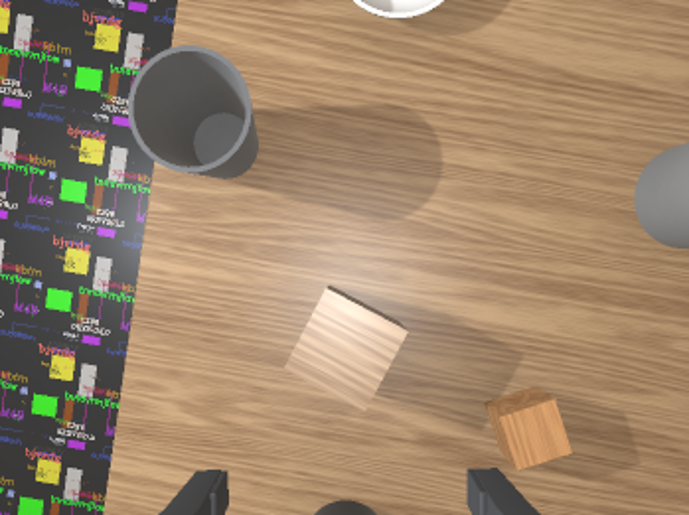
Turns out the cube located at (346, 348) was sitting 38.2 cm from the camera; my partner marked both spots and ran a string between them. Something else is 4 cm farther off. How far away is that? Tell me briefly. It works out to 42.2 cm.
